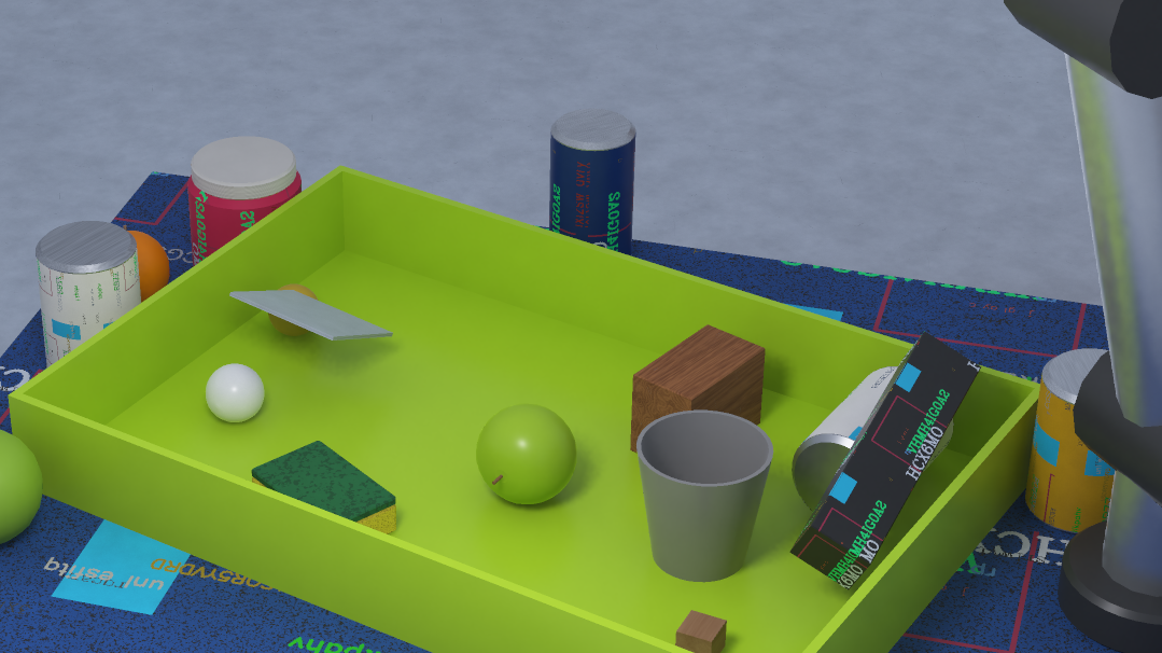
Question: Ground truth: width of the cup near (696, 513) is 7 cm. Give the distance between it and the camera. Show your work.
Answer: True size = 7.0 cm (as stated)
Edges: (644, 496), (761, 496)
Size in pixels = 761 - 644 = 117 px
Focal length ≈ 2730 px
Distance from the camera = focal length * true size / size in pixels = 2730 * 7.0 / 117 = 163.3 cm
